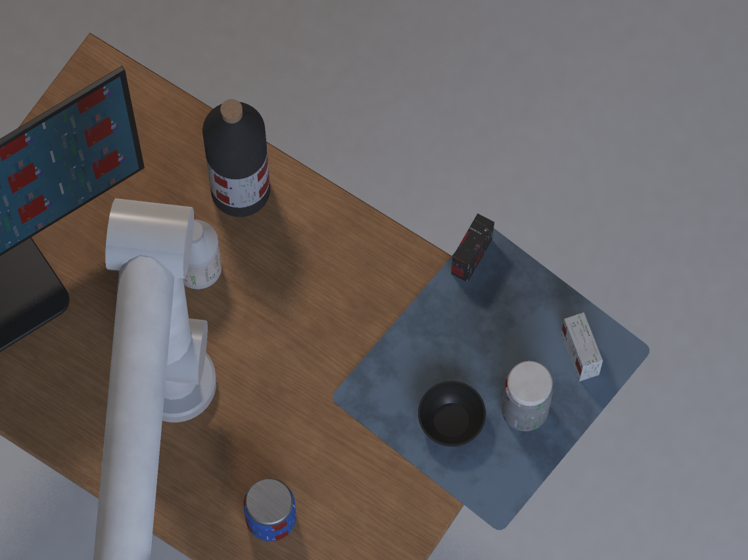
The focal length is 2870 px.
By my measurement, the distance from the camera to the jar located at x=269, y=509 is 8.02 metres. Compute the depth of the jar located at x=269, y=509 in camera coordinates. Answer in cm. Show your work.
Distance ≈ 802.0 cm (as stated)
So the depth is 802.0 cm.
